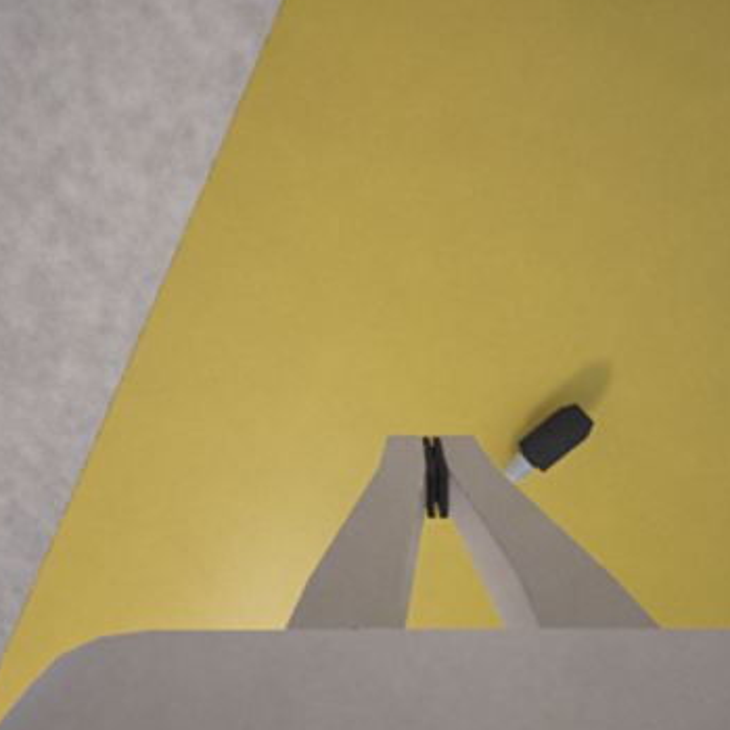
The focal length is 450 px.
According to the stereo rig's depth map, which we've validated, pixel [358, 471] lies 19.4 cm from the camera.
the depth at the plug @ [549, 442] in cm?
16.5
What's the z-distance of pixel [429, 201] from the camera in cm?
15.8
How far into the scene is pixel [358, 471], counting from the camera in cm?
19.4
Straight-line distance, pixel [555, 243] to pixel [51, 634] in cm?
30.2
